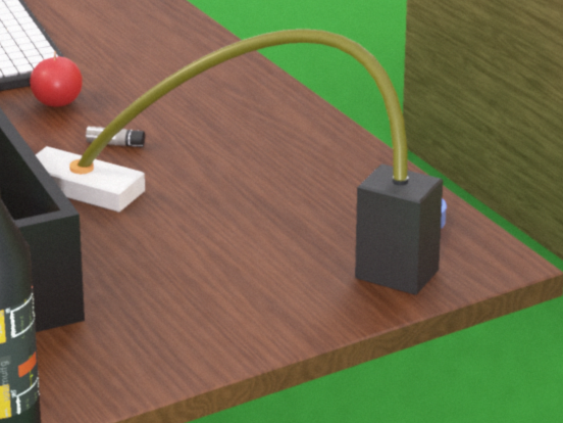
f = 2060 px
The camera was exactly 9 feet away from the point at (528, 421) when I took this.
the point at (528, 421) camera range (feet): 9
